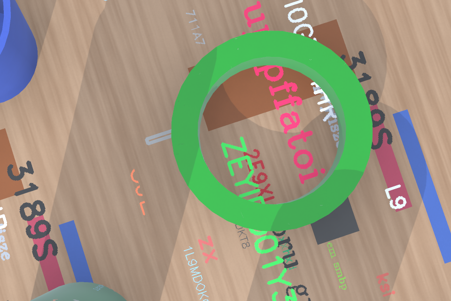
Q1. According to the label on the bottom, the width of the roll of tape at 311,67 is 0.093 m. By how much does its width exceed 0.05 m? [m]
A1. 0.043 m

